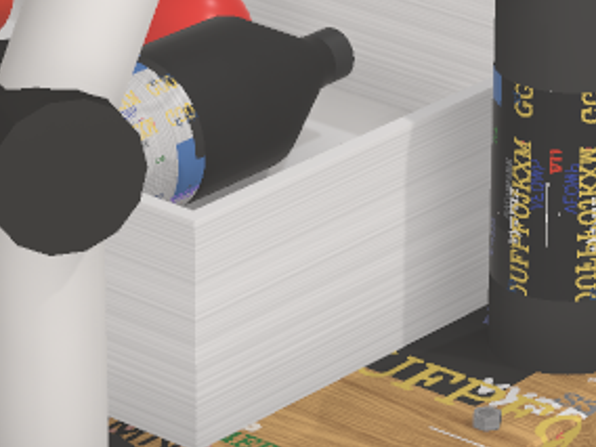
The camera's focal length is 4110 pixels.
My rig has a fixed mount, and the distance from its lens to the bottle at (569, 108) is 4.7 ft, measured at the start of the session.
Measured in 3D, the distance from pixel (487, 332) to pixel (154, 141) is 0.5 ft.
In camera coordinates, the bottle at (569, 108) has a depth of 4.7 ft.
